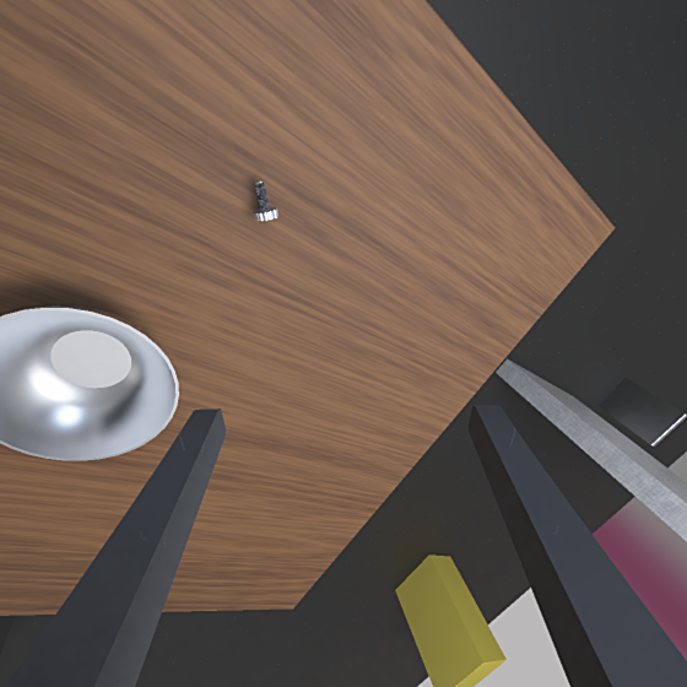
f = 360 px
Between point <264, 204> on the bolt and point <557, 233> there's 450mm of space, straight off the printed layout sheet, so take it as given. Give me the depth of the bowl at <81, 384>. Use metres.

The bowl at <81, 384> sits 0.454 m from the camera.

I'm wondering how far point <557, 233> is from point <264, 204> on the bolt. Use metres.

Measured point to point, point <264, 204> on the bolt and point <557, 233> are 0.45 m apart.

